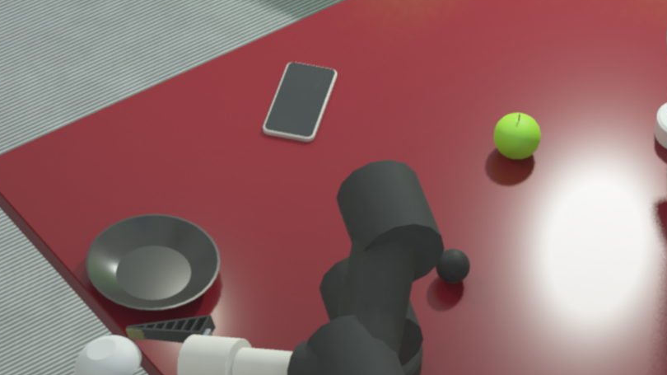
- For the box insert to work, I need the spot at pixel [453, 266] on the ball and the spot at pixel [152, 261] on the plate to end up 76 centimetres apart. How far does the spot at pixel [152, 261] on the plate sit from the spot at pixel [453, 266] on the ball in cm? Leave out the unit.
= 37
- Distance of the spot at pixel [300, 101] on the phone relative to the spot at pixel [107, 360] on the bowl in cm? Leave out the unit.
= 60
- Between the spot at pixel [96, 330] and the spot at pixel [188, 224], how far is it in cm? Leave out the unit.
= 78
